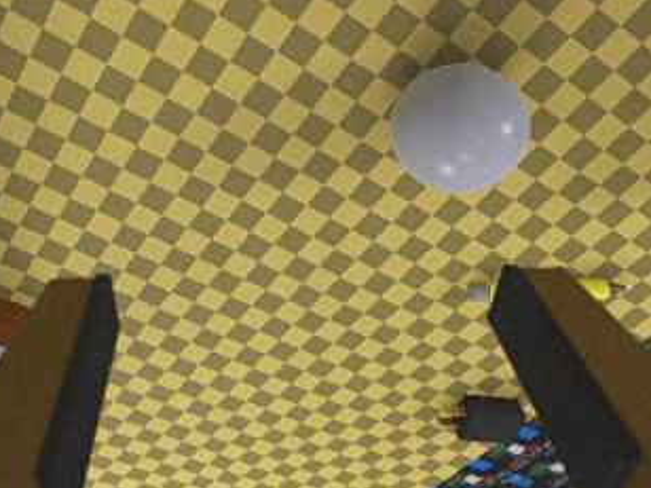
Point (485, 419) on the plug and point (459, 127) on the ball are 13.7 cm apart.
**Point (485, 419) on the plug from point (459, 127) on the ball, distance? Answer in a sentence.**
I get 13.7 cm.

